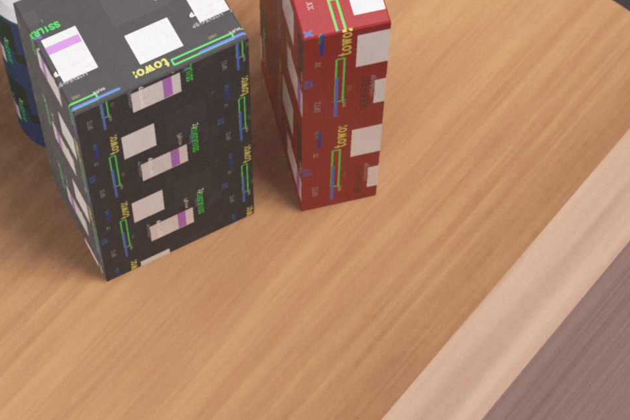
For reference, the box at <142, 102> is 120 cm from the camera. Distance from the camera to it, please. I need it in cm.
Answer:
120 cm
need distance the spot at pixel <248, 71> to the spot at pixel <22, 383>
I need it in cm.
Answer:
28.5 cm
